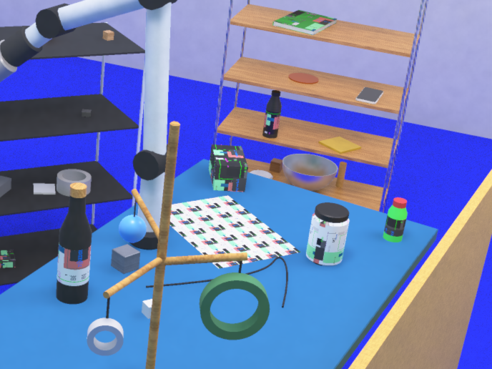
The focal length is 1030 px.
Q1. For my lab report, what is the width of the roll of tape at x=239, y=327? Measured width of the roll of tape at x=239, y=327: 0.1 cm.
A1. About 0.1m, going by the photo. Is 0.1 cm a typo?

